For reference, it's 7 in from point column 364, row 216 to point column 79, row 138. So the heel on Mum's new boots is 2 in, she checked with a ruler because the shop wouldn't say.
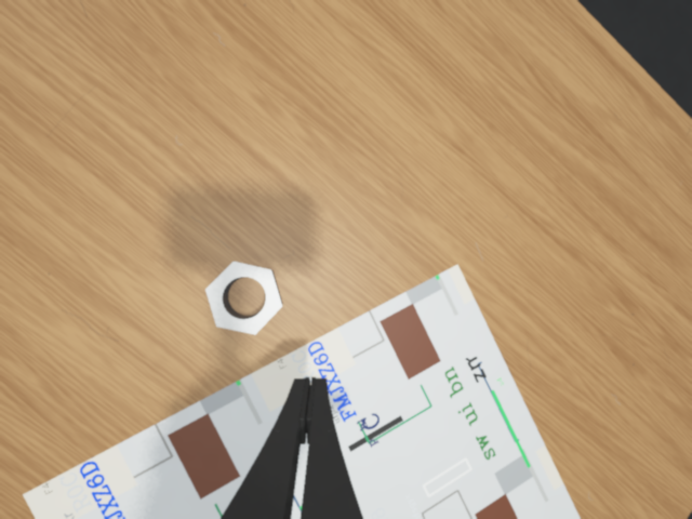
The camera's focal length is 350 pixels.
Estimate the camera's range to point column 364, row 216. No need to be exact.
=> around 9 in
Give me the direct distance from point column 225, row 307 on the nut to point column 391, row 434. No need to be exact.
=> around 5 in
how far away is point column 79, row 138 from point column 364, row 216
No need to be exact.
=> 7 in
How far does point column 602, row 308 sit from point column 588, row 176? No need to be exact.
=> around 4 in
